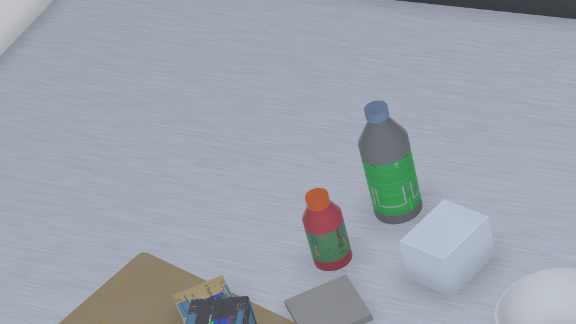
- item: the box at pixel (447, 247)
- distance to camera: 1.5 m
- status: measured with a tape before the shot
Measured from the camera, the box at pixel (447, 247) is 1.5 m away.
